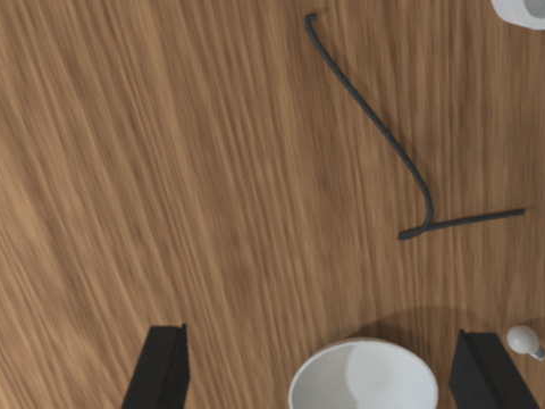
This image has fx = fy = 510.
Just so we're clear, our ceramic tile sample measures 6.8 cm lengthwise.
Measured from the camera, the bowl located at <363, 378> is 50.4 cm away.
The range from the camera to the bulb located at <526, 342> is 45.6 cm.
